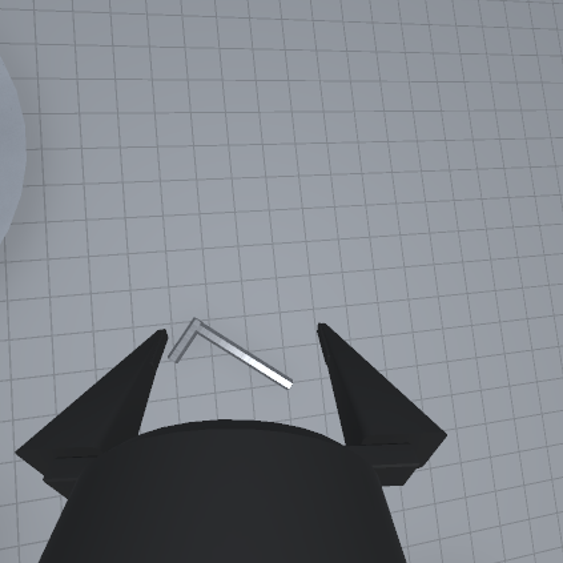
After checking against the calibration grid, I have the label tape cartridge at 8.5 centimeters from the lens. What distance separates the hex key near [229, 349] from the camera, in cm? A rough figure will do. 16
